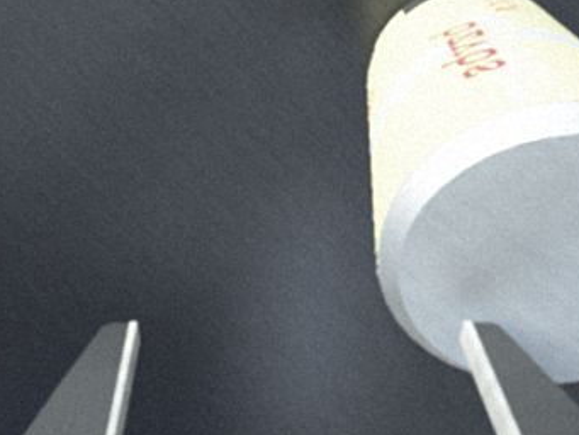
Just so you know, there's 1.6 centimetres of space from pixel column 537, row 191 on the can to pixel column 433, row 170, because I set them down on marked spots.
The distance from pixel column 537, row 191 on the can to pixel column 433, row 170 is 1.6 centimetres.
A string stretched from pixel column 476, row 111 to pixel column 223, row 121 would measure 12.6 centimetres.
